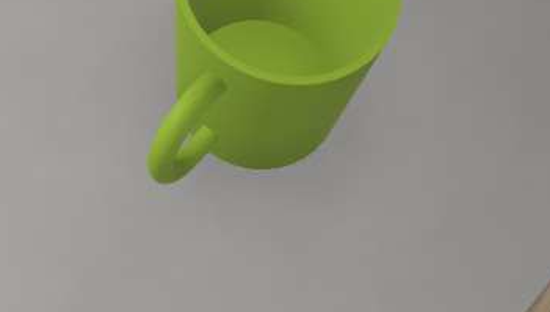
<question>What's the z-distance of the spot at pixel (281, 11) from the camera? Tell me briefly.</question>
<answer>About 32.3 centimetres from the camera.</answer>
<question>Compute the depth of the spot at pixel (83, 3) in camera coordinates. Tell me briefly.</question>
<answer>Approximately 32.7 centimetres.</answer>
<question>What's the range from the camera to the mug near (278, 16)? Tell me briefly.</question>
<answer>About 32.8 centimetres from the camera.</answer>
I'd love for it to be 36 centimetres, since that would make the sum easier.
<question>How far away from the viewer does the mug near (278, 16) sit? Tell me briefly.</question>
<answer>Looks like 32.8 centimetres.</answer>
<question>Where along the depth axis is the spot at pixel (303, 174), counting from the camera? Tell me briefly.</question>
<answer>Roughly 31.5 centimetres.</answer>
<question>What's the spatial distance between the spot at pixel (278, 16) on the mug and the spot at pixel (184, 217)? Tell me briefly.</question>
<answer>Close to 11.2 centimetres.</answer>
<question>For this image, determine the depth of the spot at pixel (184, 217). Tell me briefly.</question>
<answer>About 30.1 centimetres from the camera.</answer>
